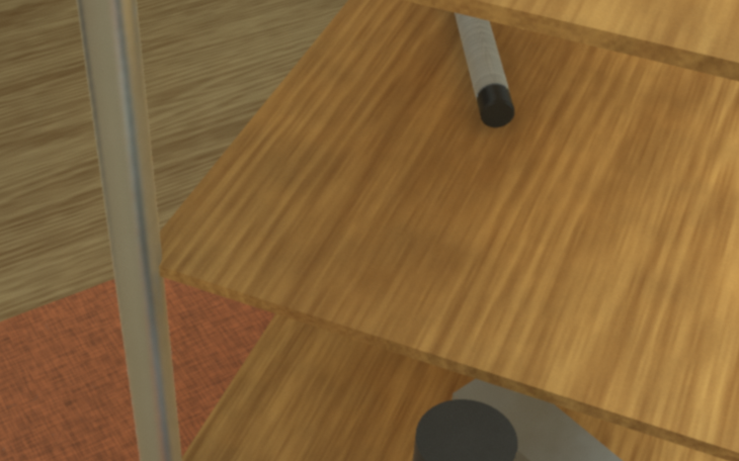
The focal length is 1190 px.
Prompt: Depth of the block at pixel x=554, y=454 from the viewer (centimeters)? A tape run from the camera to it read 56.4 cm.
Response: 56.4 cm.

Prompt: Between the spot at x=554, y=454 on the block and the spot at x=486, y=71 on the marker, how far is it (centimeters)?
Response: Straight line: 18.4 cm.

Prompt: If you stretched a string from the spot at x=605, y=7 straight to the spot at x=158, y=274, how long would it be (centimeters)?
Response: 21.3 cm

